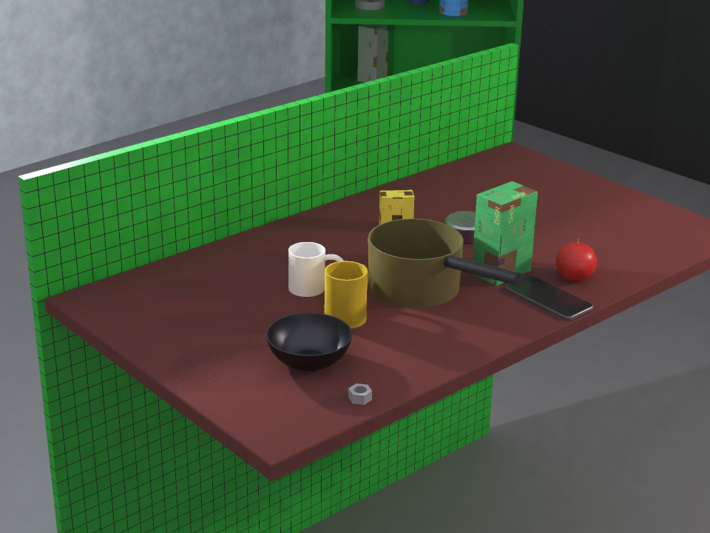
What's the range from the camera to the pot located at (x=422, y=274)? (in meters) 2.24 m
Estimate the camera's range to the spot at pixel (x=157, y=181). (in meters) 2.37 m
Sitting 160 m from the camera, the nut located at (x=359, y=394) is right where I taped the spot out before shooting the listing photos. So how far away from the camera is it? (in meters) 160 m can't be right. It looks like about 1.99 m.
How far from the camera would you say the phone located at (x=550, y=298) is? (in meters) 2.3 m
